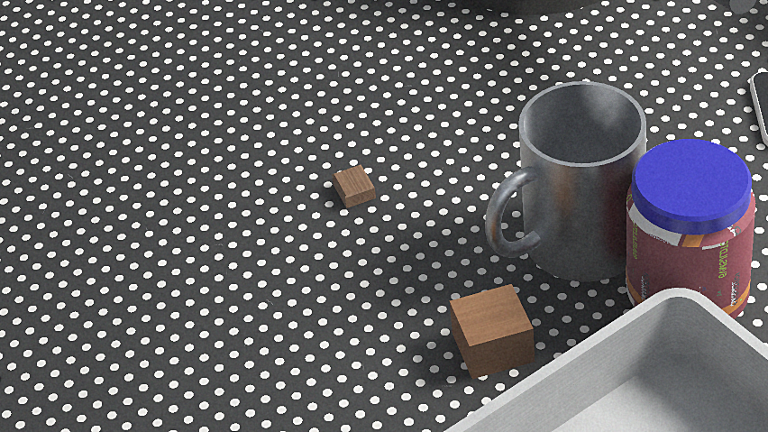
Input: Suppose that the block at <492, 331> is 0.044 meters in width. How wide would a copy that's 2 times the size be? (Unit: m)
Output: 0.088 metres
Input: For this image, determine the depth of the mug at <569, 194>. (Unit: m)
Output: 1.056 metres
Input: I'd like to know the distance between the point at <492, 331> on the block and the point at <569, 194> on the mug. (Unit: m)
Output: 0.093 metres
